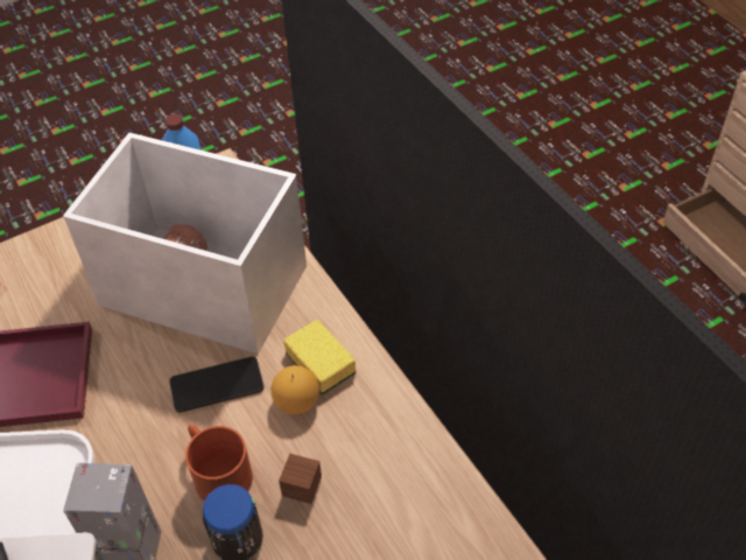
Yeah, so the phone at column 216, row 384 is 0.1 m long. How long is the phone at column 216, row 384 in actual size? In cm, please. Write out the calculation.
Physical span = 10.0 cm (given)
Answer: 10.0 cm
